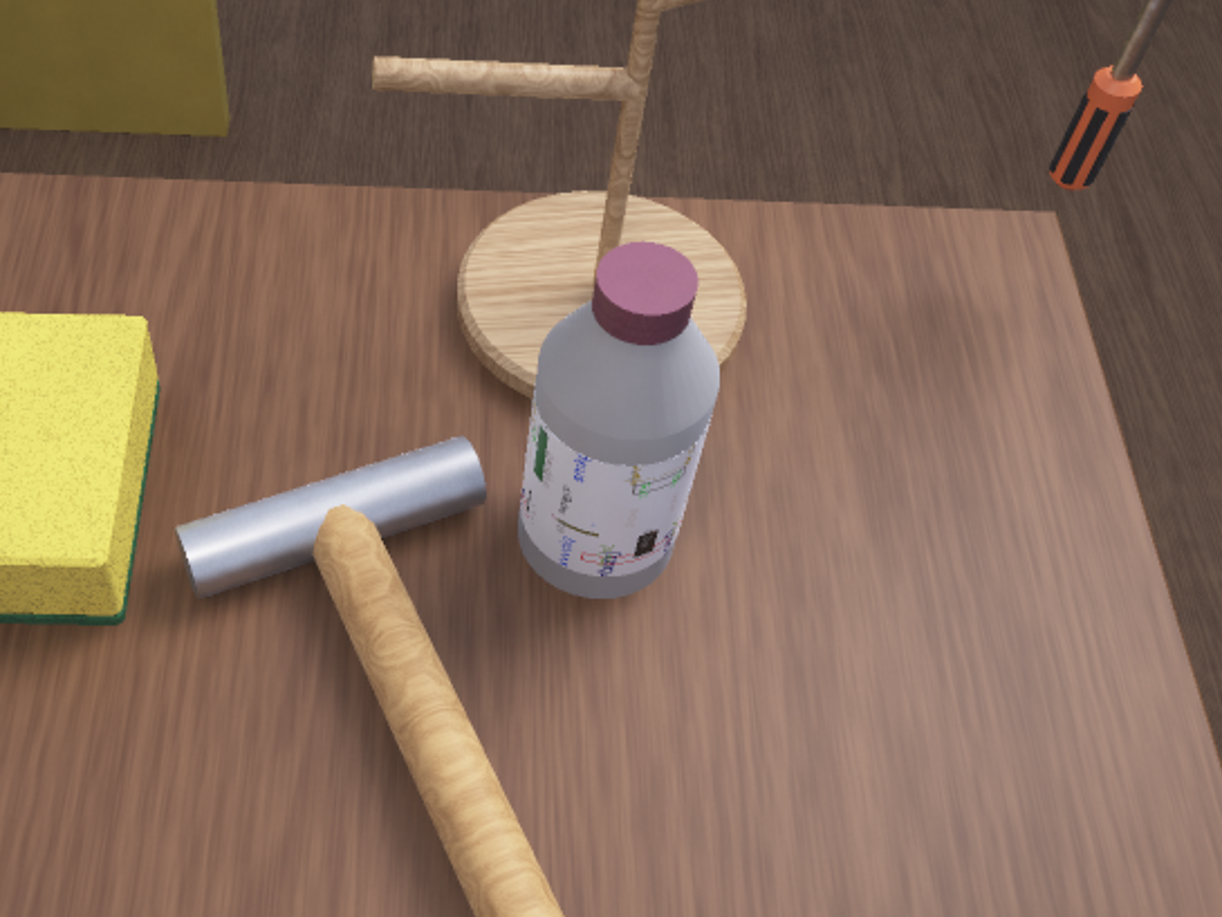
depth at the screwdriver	521 mm.
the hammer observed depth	448 mm.
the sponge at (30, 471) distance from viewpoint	495 mm.
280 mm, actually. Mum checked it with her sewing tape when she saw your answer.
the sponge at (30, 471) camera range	280 mm.
